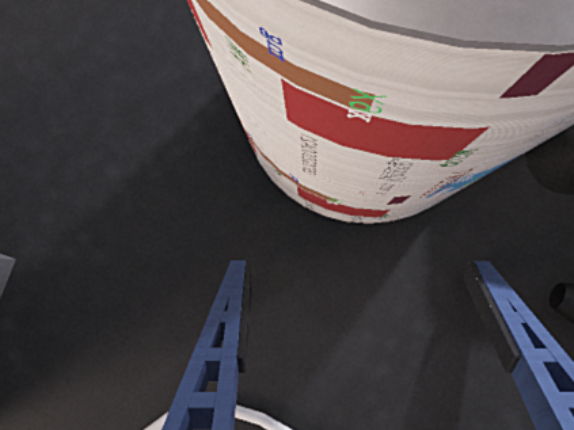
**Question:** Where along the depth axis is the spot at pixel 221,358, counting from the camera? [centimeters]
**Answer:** approx. 9.9 cm

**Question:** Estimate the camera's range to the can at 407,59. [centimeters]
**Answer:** approx. 3.5 cm

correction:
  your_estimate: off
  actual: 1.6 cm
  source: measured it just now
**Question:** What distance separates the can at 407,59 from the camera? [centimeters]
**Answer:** 1.6 cm

